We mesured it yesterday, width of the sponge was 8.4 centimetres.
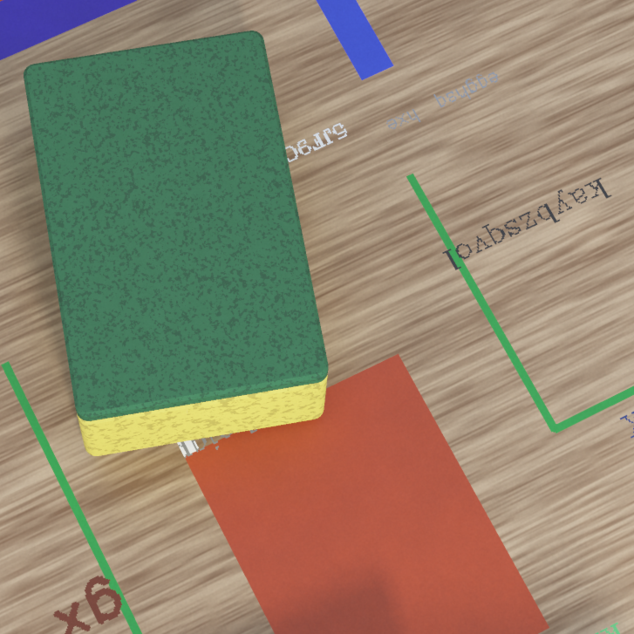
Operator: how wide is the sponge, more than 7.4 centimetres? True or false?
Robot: true
